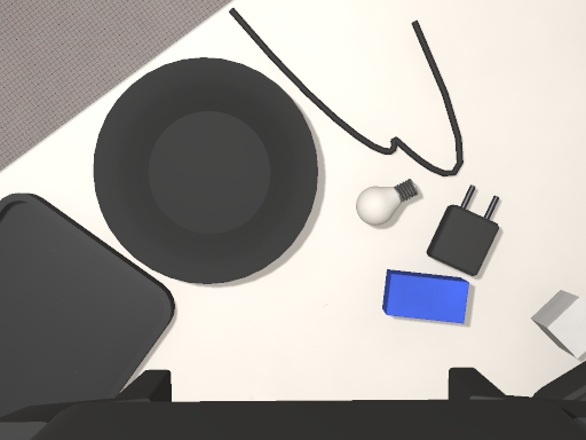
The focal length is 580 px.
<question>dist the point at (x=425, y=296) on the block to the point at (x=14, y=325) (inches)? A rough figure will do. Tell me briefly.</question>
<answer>~12in</answer>
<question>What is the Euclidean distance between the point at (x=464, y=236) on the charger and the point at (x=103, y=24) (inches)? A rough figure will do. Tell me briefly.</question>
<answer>Somewhere around 43in.</answer>
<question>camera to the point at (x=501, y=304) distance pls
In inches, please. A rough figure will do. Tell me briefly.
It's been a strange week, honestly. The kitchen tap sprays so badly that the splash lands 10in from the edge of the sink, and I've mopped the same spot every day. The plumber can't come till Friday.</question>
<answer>Roughly 17in from the viewpoint.</answer>
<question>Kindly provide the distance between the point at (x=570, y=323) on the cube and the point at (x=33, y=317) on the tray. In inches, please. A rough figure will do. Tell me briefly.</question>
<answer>Roughly 16in.</answer>
